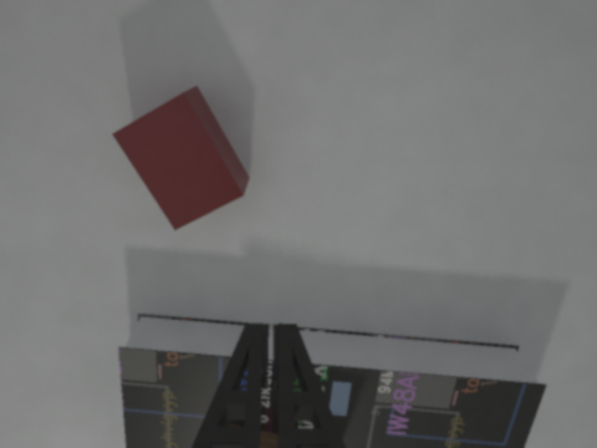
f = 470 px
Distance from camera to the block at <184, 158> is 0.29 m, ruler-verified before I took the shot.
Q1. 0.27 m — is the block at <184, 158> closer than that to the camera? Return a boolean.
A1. false

